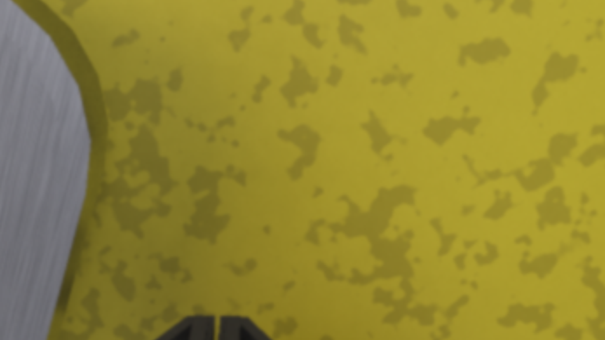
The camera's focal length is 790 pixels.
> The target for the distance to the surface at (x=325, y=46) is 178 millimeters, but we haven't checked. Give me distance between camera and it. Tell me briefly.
Looks like 238 millimeters.
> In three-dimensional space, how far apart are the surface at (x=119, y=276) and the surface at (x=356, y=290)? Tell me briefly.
Roughly 77 millimeters.
